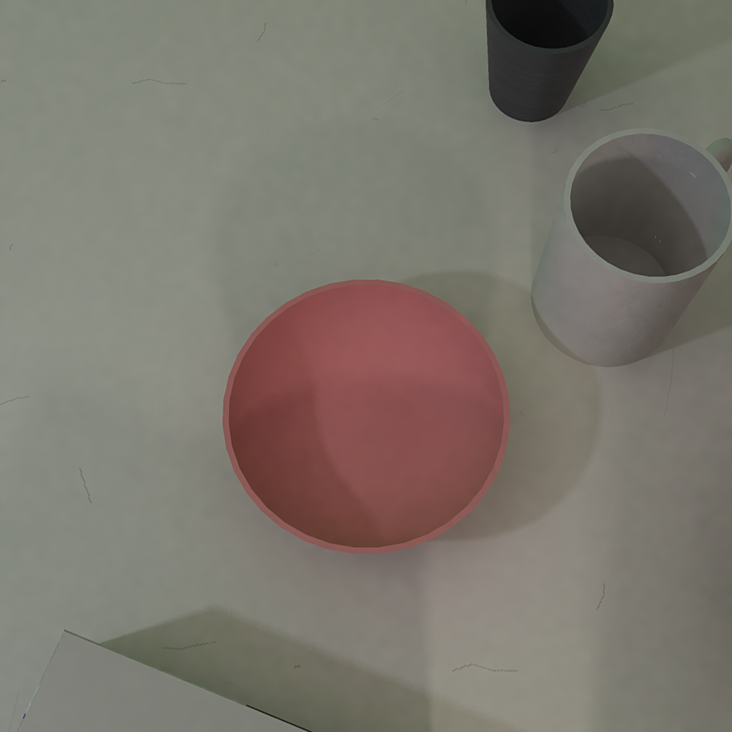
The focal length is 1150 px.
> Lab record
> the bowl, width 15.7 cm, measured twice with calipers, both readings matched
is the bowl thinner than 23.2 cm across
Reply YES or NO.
YES
